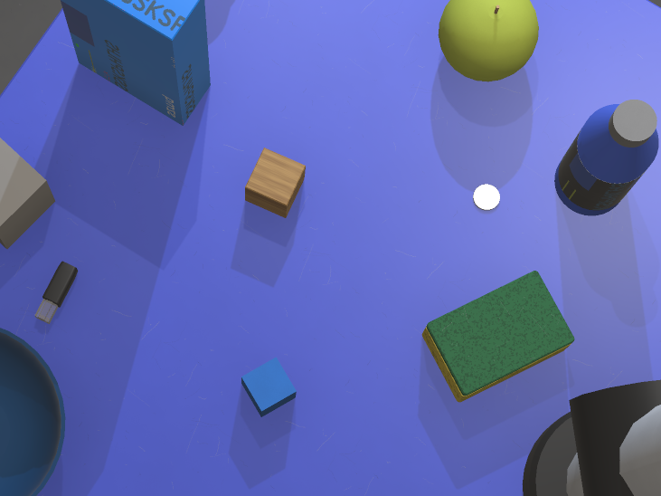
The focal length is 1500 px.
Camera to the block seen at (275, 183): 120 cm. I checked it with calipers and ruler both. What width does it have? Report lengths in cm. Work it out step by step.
Distance from the camera ≈ 120.0 cm, as given
Edges: (252, 172), (297, 192)
Apparent span = √((297 - 252)² + (192 - 172)²) = 49 px
Actual span = distance from the camera × apparent span / focal length = 120.0 × 49 / 1500 = 3.9 cm
